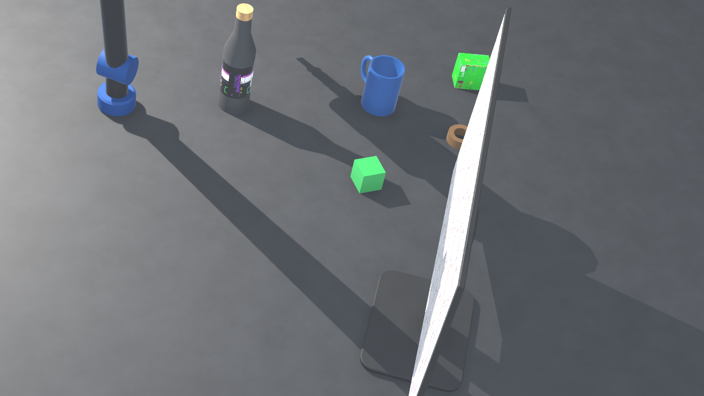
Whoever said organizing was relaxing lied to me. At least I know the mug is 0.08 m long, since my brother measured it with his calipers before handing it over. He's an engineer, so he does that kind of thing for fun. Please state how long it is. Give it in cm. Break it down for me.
Real size = 8.0 cm (your figure)
So the length is 8.0 cm.
